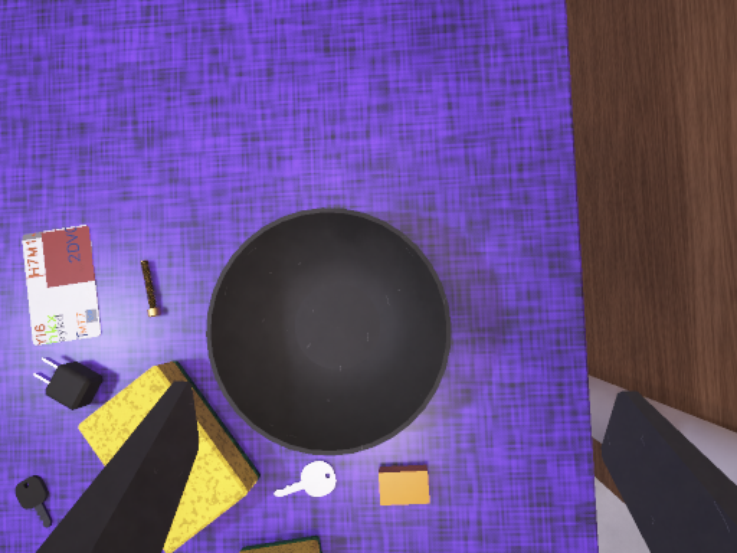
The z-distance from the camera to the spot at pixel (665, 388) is 666 mm.
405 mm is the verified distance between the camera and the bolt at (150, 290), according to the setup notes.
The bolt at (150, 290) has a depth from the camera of 405 mm.
